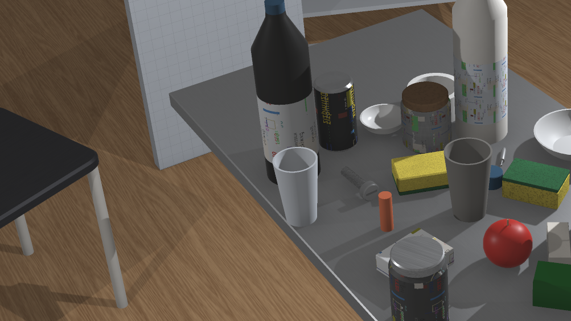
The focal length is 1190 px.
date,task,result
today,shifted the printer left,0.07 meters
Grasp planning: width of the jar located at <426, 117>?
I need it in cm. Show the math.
Depth ≈ 194.6 cm
Opposite edges: (401, 118), (450, 116)
Span in pixels = √((450 - 401)² + (118 - 116)²) = 49 px
Physical span = depth · span in pixels / focal length = 194.6 · 49 / 1190 = 8.0 cm
